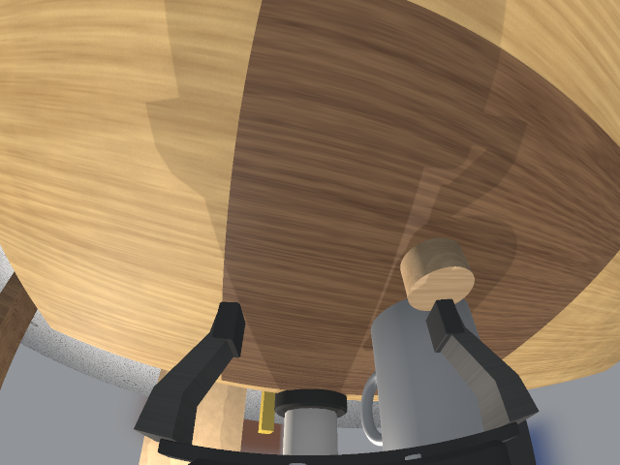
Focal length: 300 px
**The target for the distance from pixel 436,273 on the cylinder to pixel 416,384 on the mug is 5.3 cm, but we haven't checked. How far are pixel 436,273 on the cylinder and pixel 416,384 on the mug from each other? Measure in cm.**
6.4

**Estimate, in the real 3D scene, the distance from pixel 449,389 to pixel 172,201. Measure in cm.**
17.5

